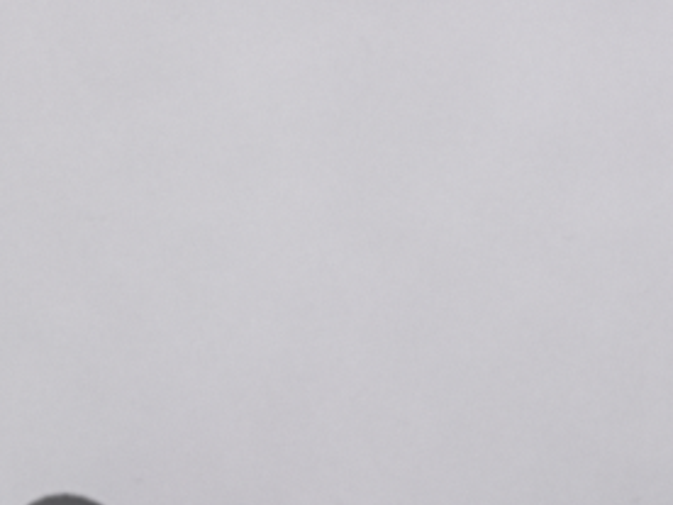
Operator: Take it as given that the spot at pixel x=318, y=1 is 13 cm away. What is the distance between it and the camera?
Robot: 13 cm
